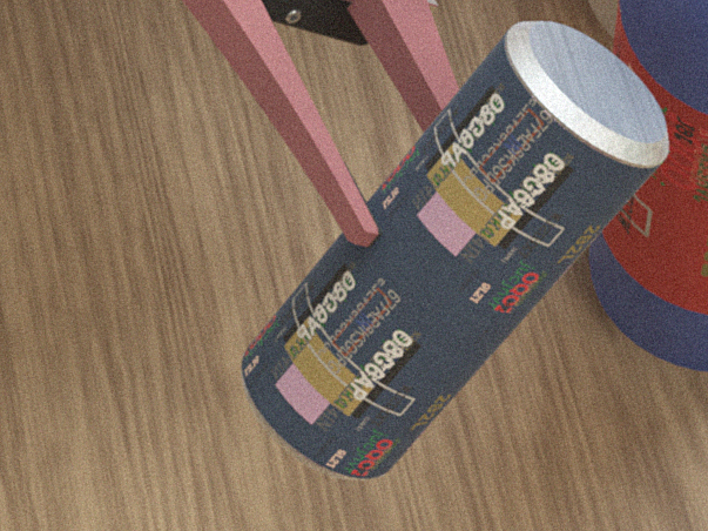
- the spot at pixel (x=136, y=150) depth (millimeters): 970
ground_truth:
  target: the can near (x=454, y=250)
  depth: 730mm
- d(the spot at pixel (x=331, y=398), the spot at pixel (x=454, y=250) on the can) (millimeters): 60
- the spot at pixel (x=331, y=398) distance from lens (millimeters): 758
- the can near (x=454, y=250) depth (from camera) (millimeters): 730
